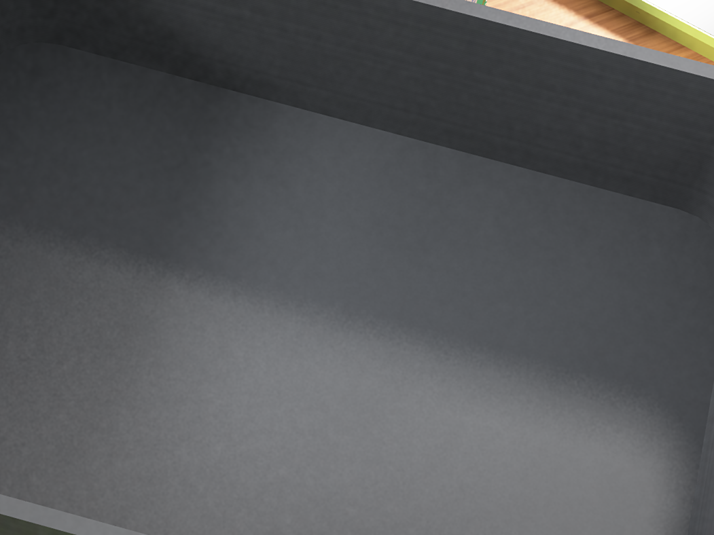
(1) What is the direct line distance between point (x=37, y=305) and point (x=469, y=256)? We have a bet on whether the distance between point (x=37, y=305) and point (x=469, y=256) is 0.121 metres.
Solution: 0.103 metres
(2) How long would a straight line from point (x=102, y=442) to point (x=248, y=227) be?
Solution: 0.065 metres
